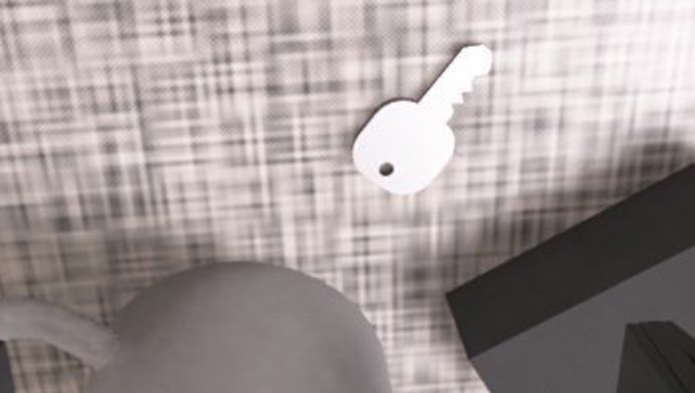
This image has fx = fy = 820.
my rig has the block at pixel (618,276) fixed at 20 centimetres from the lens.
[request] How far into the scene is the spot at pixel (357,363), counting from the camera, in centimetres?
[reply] 20.3 centimetres
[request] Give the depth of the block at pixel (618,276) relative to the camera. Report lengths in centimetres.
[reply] 20 centimetres
